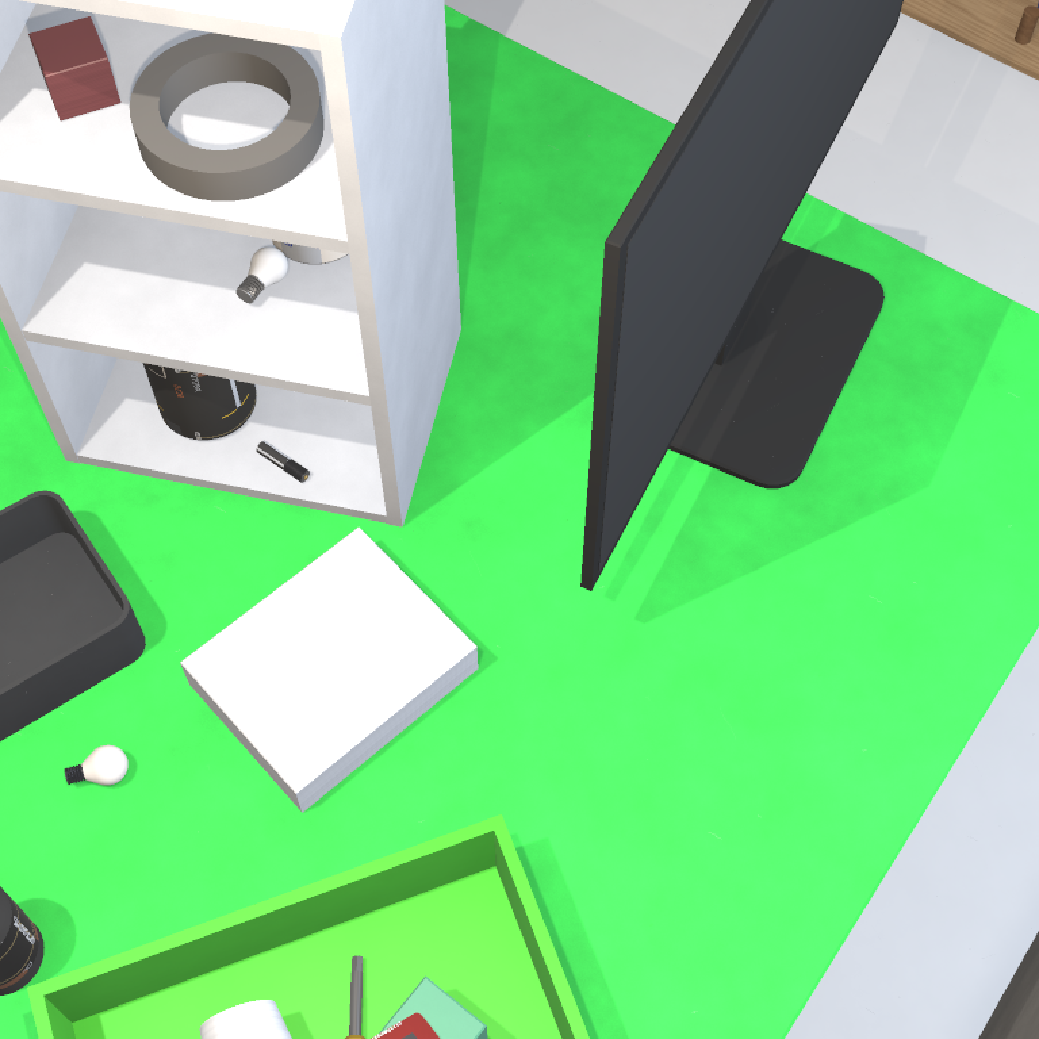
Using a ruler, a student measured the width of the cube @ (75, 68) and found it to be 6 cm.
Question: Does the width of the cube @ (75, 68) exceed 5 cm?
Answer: Yep

